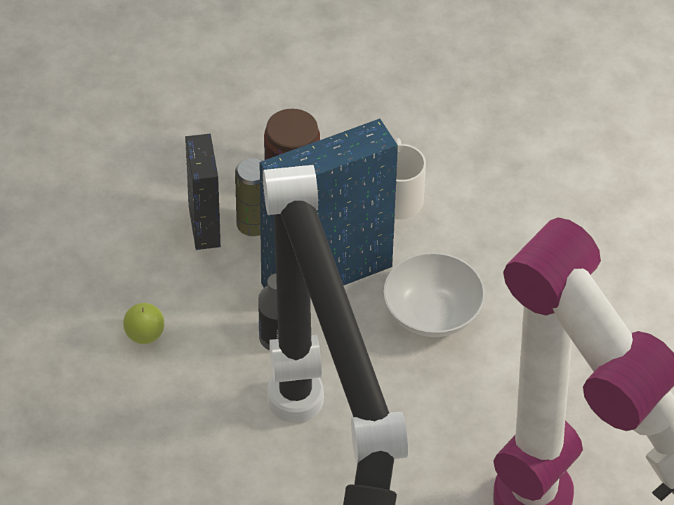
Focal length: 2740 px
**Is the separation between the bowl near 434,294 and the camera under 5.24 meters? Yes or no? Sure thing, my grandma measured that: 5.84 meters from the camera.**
No

